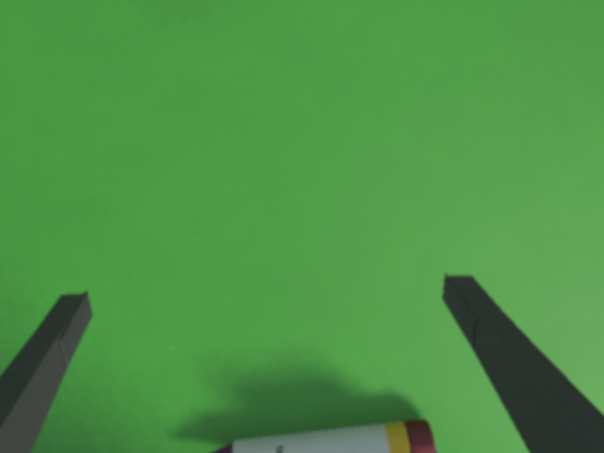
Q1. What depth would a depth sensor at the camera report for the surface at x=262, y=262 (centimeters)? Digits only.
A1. 20.4

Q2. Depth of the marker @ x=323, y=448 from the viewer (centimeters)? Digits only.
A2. 23.3

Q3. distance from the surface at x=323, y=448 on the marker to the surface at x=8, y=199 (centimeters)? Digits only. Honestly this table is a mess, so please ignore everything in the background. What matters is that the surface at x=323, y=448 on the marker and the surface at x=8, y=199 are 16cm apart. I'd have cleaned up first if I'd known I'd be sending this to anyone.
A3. 16

